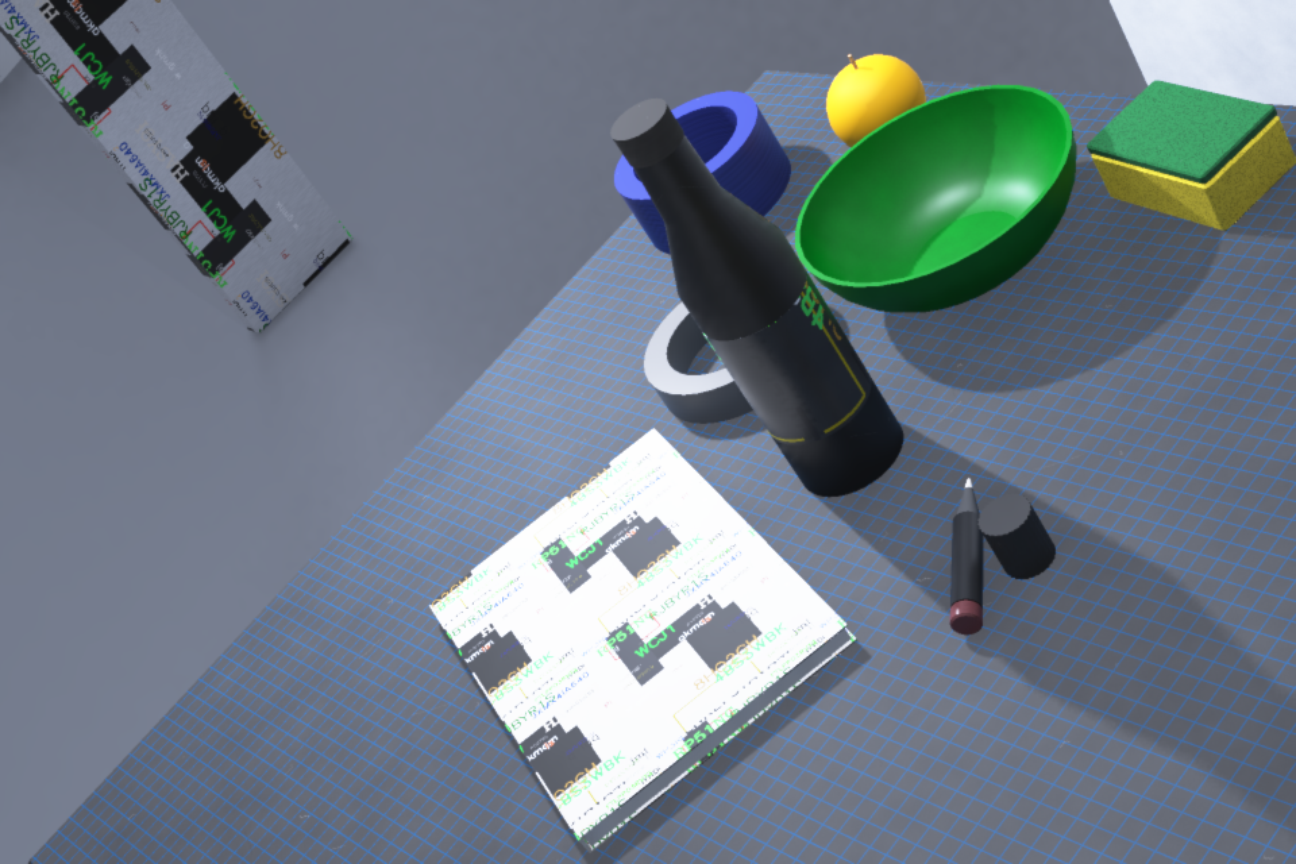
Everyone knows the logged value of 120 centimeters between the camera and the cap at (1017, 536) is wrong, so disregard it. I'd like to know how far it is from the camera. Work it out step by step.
Real size ≈ 3.9 cm
Endpoints: (995, 500), (1039, 573)
Size in pixels = √((1039 − 995)² + (573 − 500)²) = 85 px
Focal length ≈ 2050 px
Distance = focal length × real size / size in pixels = 2050 × 3.9 / 85 = 94.1 cm
